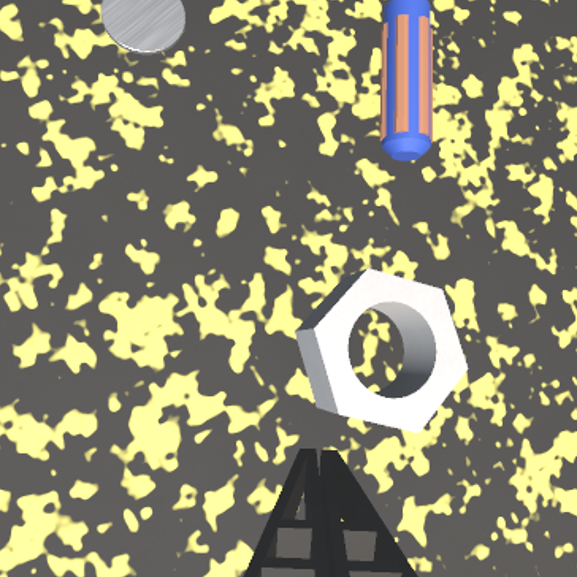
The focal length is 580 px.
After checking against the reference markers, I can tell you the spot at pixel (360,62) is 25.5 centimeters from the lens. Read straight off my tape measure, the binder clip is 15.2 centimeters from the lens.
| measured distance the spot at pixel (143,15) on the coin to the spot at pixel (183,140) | 5.5 centimeters |
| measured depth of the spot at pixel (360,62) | 25.5 centimeters |
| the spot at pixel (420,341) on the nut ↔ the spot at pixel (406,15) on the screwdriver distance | 13.9 centimeters |
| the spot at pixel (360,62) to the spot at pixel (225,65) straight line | 6.2 centimeters |
